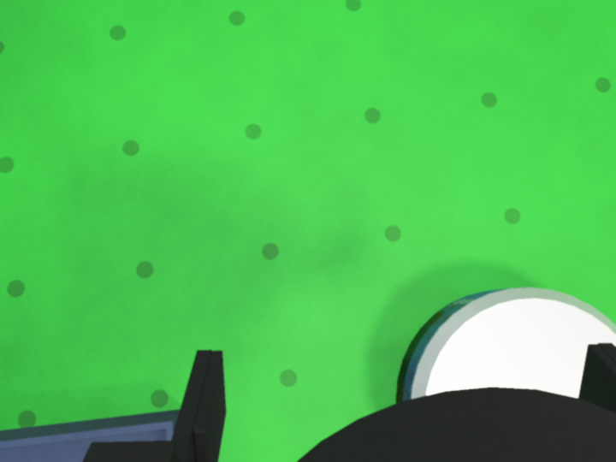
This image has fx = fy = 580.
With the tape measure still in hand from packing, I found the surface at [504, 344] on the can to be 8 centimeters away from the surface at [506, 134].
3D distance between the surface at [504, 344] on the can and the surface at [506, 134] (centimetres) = 8
